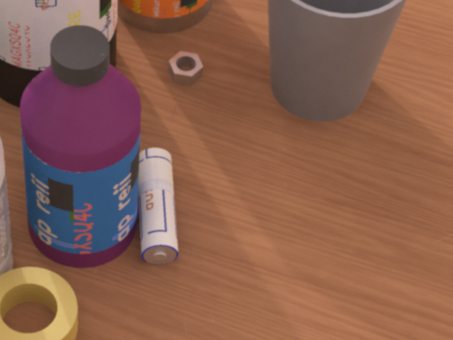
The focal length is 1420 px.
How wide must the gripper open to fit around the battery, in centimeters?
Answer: I'd say 2 cm.
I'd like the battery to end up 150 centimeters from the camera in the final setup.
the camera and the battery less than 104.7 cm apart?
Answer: Yes.
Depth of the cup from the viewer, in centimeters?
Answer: 81.6 cm from the camera.
